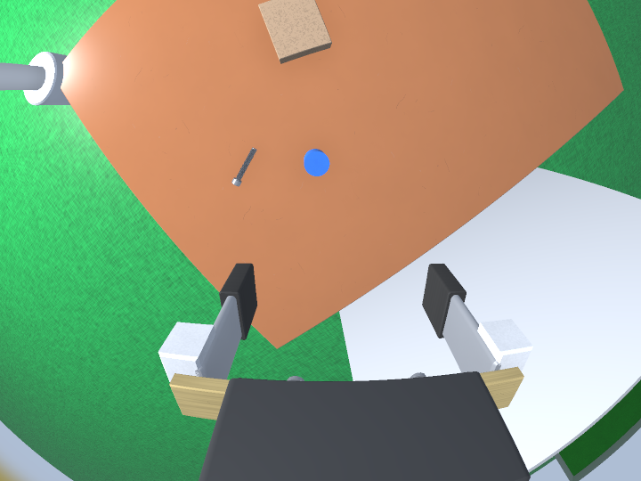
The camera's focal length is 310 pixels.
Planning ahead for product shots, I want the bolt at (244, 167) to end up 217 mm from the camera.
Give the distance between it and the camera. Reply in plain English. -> The bolt at (244, 167) is at a depth of 389 mm.
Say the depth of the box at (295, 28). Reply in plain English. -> The distance between the lens and the box at (295, 28) is 313 mm.
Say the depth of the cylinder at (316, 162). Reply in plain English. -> The cylinder at (316, 162) is at a depth of 356 mm.
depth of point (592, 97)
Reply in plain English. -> Point (592, 97) sits 373 mm from the camera.
